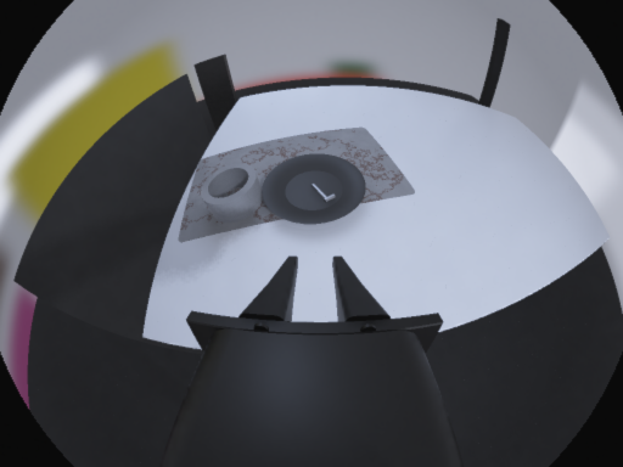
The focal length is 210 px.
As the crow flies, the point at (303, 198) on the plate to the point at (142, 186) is 51.9 centimetres.
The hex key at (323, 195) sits 34 centimetres from the camera.
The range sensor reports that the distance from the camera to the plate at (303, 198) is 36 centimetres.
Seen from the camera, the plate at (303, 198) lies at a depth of 36 centimetres.
